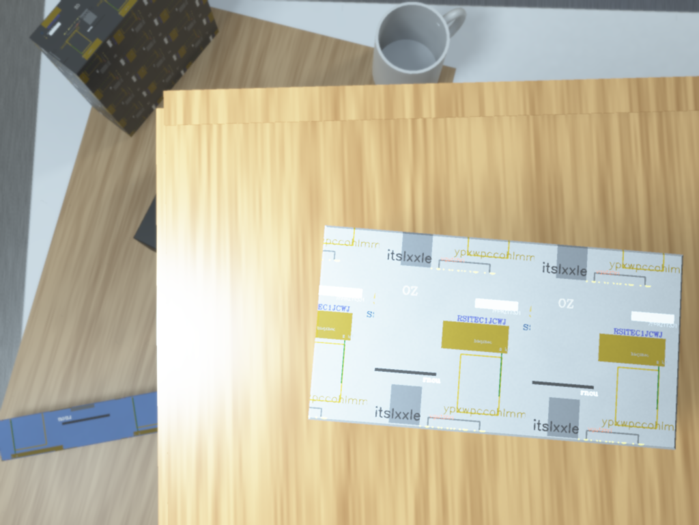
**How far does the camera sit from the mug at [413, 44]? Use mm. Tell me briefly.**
I'd estimate 1077 millimetres.

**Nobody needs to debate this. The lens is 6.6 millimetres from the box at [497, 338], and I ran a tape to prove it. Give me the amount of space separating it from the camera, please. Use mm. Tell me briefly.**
6.6 millimetres can't be right. It looks like about 341 millimetres.

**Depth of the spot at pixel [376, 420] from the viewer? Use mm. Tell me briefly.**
Roughly 337 millimetres from the viewpoint.

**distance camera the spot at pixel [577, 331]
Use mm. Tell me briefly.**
About 341 millimetres.

